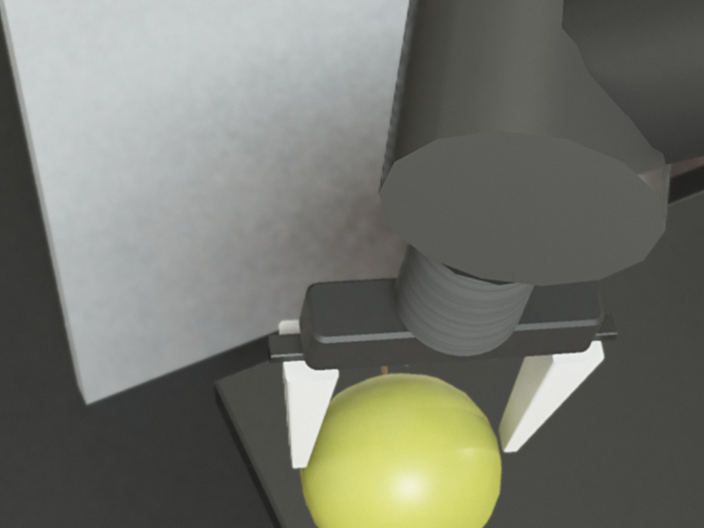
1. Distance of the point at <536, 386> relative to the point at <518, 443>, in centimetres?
5.7 centimetres
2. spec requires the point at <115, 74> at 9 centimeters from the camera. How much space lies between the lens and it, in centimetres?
159.9 centimetres
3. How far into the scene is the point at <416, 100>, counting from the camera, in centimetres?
71.7 centimetres
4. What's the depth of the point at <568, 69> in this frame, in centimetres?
70 centimetres
